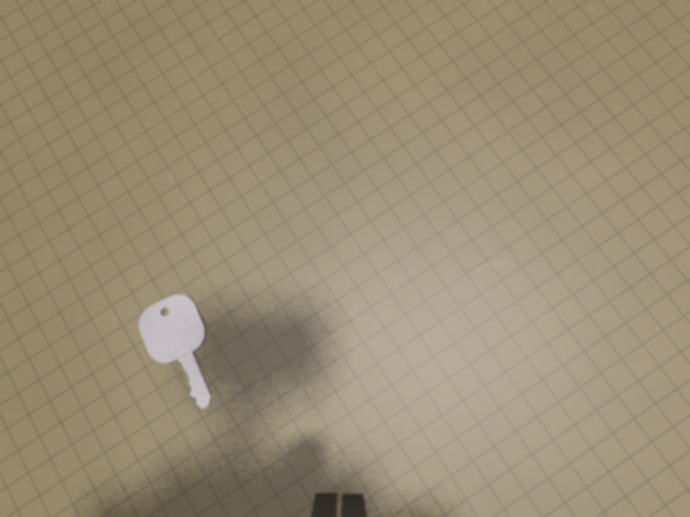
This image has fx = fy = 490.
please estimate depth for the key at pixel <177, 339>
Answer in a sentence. The depth is 21.9 centimetres.
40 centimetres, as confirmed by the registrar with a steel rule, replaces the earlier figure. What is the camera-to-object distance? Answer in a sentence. That's 40 centimetres.
